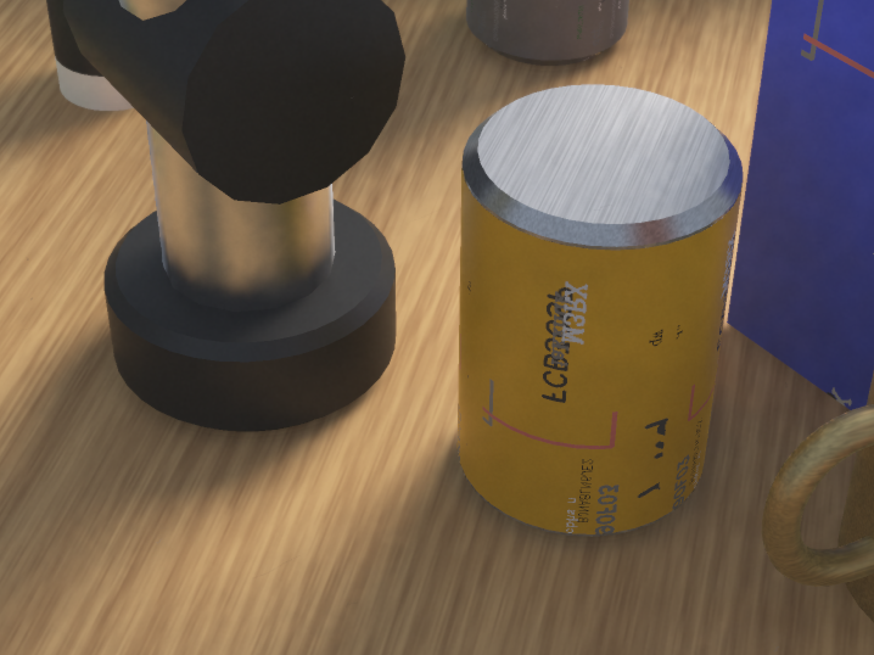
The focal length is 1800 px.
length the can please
approx. 12.6 centimetres

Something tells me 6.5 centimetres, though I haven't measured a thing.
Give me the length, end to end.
approx. 12.6 centimetres

